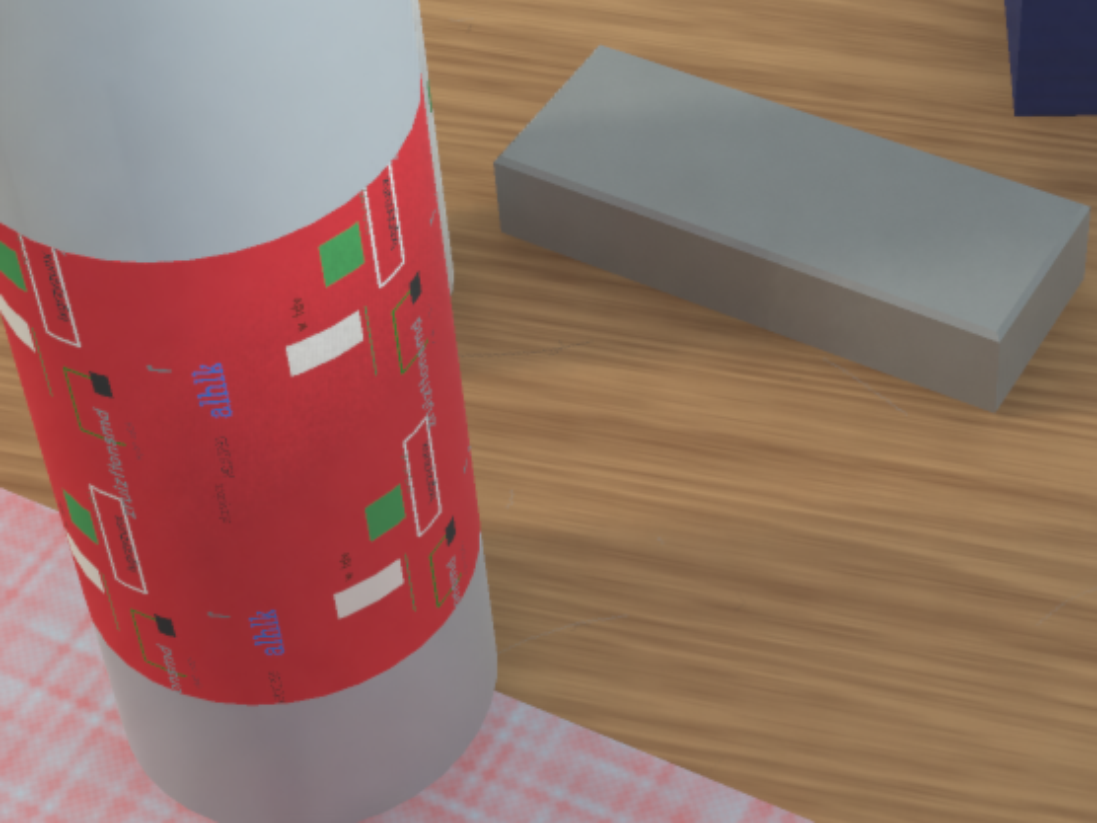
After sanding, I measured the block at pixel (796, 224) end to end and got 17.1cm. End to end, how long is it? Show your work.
Physical size = 17.1 cm (from the question)
So the length is 17.1 cm.
